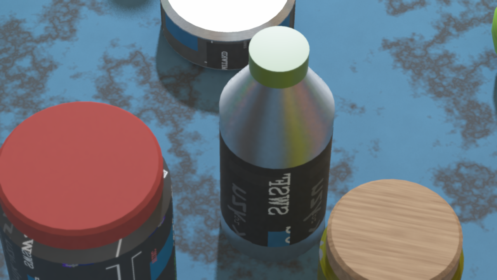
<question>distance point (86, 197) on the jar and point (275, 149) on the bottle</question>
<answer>11.9 centimetres</answer>
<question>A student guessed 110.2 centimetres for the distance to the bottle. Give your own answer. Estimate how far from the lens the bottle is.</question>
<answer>73.3 centimetres</answer>
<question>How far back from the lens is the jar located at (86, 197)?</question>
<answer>65.4 centimetres</answer>
